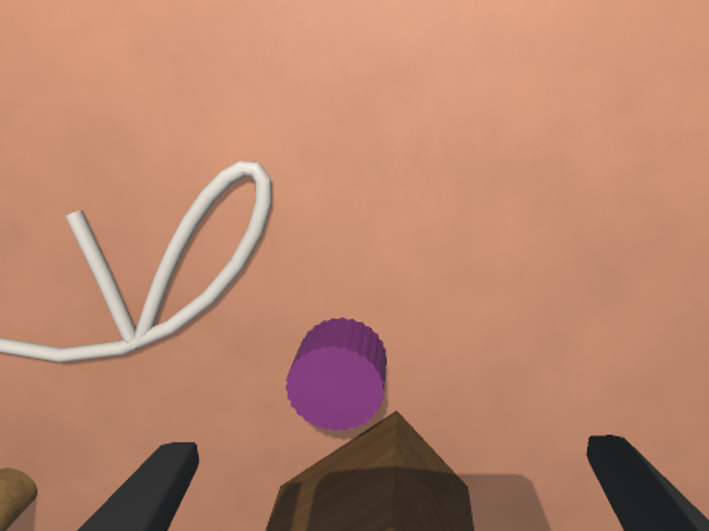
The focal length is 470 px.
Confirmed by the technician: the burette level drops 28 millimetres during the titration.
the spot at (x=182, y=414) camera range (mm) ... 232
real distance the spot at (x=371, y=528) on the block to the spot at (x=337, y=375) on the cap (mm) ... 53
